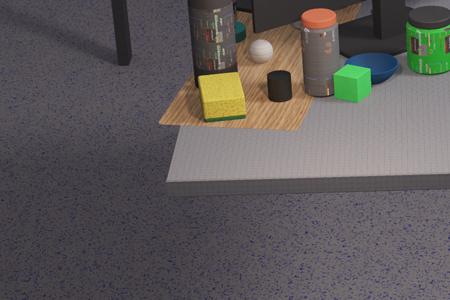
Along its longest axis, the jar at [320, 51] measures 0.5 ft.
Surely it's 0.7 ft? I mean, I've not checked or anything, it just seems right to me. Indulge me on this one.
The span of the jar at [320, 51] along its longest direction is 0.5 ft.
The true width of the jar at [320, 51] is 0.2 ft.
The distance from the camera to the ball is 10.1 ft.
